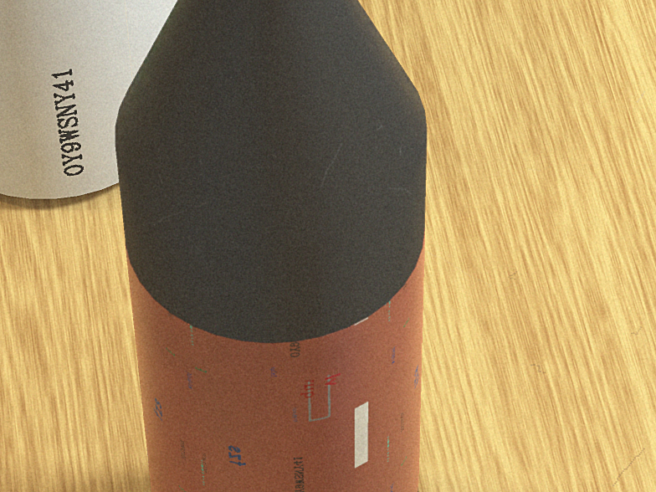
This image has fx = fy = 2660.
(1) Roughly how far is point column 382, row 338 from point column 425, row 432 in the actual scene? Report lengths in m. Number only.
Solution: 0.156
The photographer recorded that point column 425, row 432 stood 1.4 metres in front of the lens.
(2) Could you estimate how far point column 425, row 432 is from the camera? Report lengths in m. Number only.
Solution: 1.4
